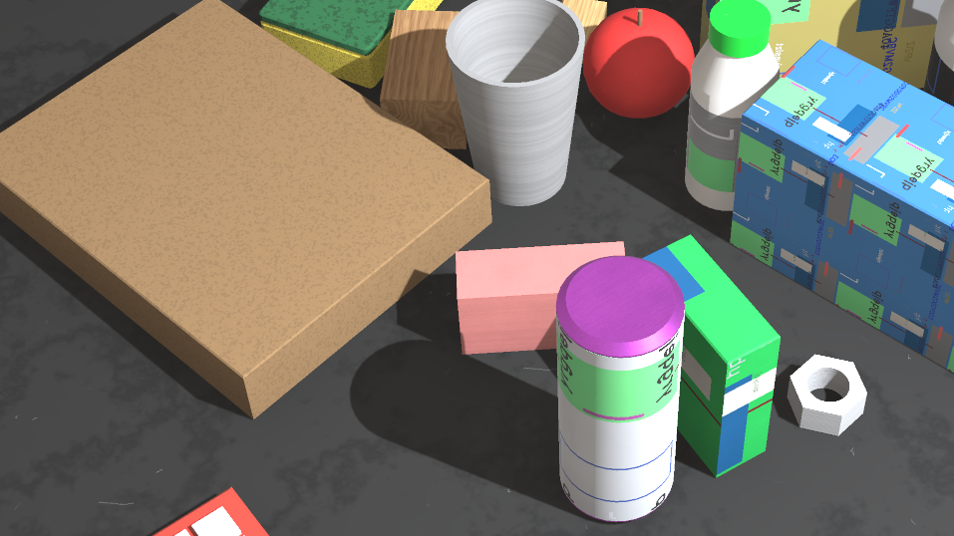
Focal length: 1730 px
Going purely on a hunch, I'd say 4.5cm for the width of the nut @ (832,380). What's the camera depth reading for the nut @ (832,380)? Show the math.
True span ≈ 3.6 cm
Edge pixels: (788, 386), (864, 403)
Span in the image = √((864 − 788)² + (403 − 386)²) = 78 px
Depth = focal length × true span ÷ span in the image = 1730 × 3.6 ÷ 78 = 79.8 cm
